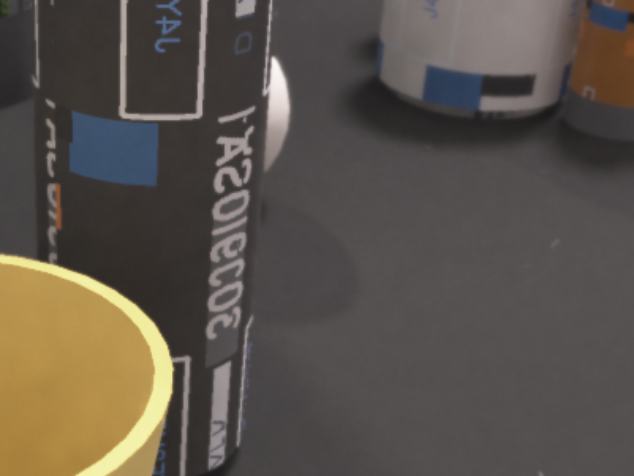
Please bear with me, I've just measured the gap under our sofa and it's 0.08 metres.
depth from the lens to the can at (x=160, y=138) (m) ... 0.248
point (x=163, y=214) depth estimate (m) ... 0.256
